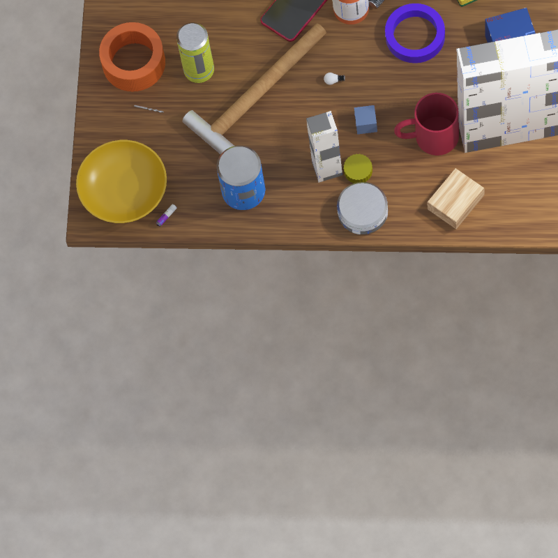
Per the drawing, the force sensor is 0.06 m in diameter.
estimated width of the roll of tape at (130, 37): 0.11 m.
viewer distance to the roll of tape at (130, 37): 5.03 m.
